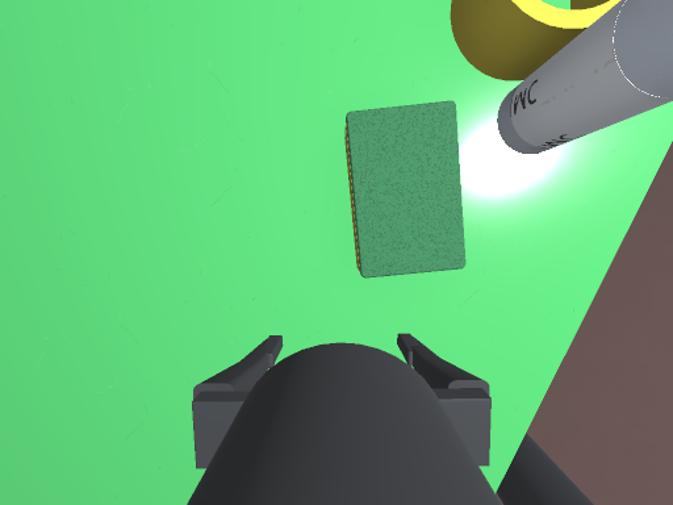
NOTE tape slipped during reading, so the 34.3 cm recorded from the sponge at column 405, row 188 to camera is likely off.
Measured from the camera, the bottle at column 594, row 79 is 11.9 cm away.
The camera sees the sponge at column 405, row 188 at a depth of 15.7 cm.
